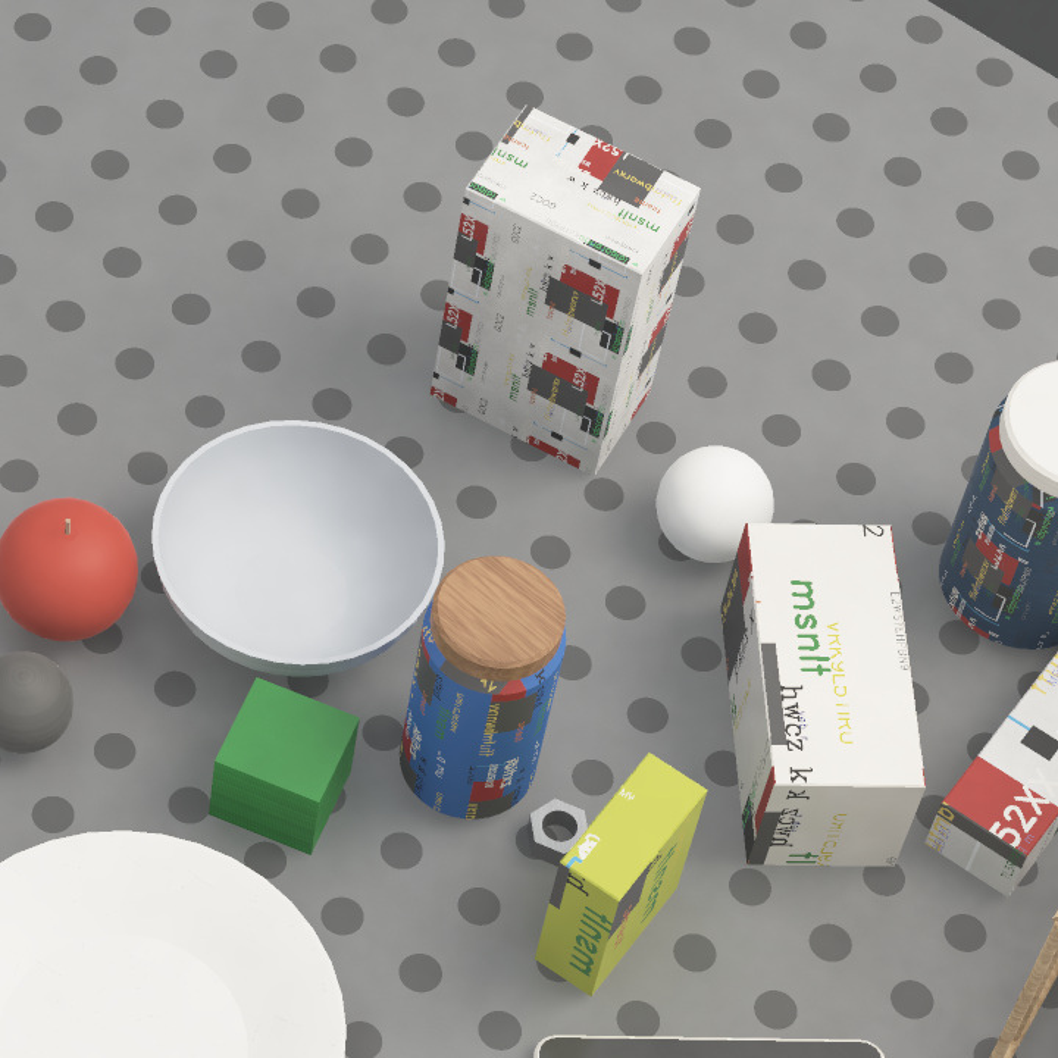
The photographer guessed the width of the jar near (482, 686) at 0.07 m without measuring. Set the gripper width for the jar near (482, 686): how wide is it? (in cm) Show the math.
Depth ≈ 181.6 cm
Opposite edges: (414, 671), (552, 703)
Span in pixels = √((552 - 414)² + (703 - 671)²) = 142 px
Focal length ≈ 4050 px
Physical span = depth × span in pixels / focal length = 181.6 × 142 / 4050 = 6.4 cm
